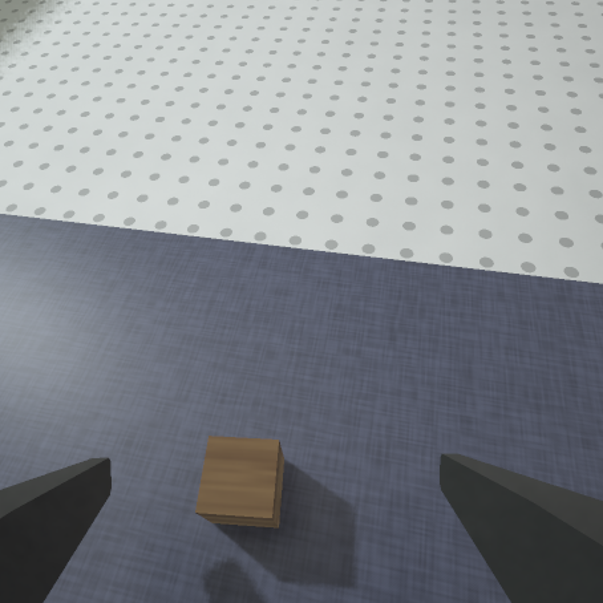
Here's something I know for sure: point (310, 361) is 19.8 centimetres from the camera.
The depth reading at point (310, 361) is 19.8 centimetres.
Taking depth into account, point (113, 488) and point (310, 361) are 9.9 centimetres apart.
